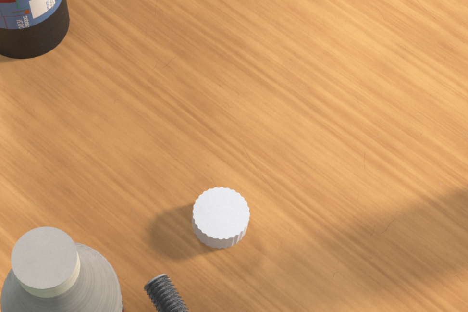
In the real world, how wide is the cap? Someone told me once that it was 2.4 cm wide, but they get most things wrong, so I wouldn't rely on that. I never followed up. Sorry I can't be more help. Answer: 4.1 cm
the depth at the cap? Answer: 54.3 cm
